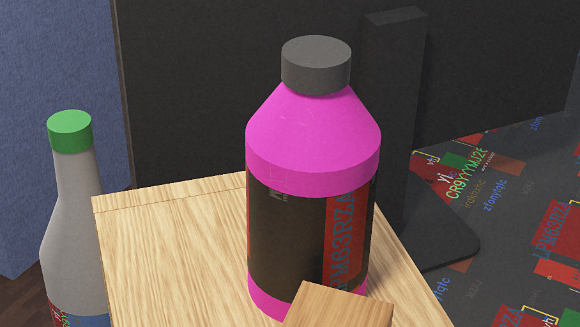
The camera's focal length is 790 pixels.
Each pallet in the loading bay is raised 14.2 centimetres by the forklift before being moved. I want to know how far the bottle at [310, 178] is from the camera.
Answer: 34 centimetres.
